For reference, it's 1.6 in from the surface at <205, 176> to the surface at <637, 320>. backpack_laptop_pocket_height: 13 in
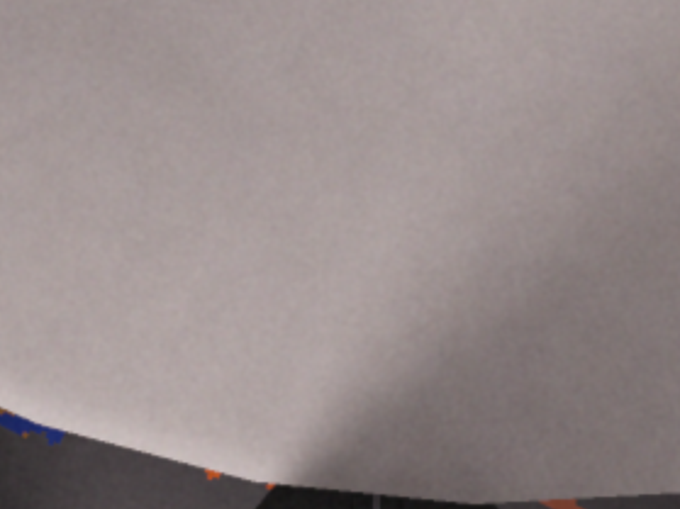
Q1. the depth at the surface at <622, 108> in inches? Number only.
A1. 3

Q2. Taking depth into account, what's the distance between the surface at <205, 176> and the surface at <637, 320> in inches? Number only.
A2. 1.6

